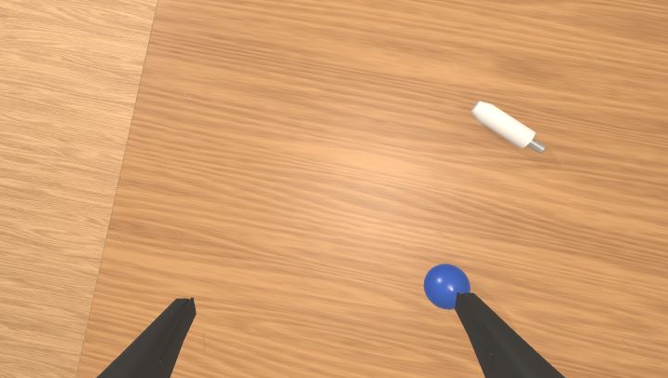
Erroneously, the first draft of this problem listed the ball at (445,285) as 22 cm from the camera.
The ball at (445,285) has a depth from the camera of 19.9 cm.
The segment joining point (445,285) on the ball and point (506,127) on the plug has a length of 10 cm.
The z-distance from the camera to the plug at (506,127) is 21.6 cm.
